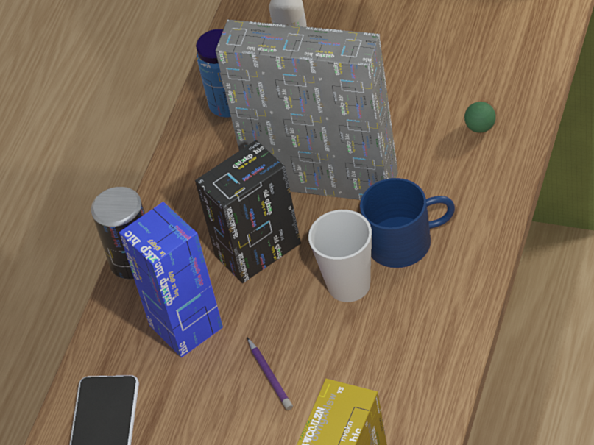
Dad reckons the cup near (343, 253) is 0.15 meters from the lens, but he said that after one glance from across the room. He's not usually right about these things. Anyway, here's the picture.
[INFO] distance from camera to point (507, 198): 2.53 meters.
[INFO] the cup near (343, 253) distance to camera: 2.47 meters.
